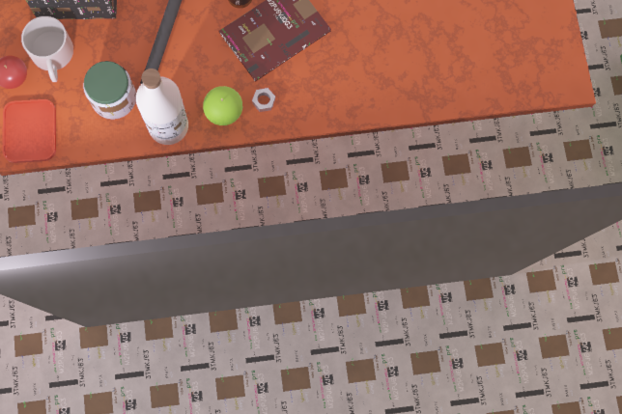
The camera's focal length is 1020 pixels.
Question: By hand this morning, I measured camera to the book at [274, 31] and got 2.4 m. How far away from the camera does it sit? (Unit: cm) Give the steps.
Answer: Distance = 240.0 cm, as given
There's nothing to calculate: the depth is 240.0 cm.
